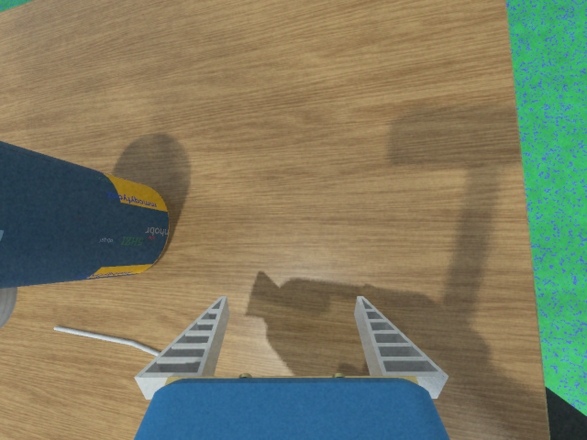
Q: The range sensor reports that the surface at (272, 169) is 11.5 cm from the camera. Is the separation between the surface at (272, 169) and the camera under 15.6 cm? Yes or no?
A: Yes.
